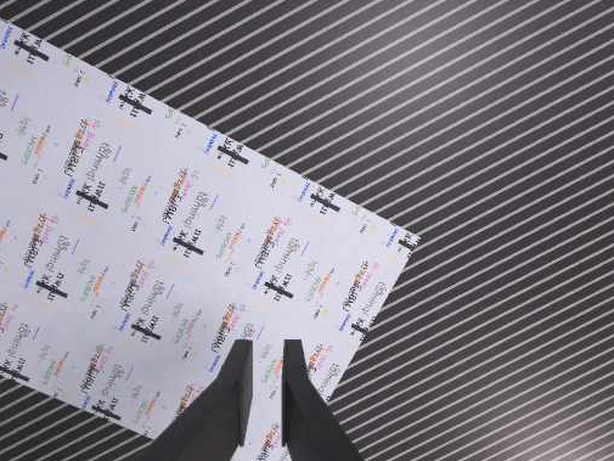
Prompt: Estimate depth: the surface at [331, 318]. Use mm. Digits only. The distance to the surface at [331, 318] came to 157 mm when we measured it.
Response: 157

